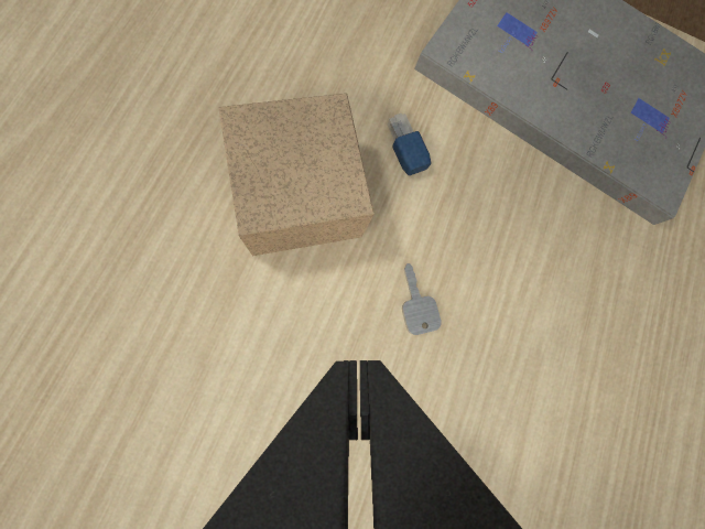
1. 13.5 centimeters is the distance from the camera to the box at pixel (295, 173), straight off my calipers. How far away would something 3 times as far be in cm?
That would be 40.5 centimeters.
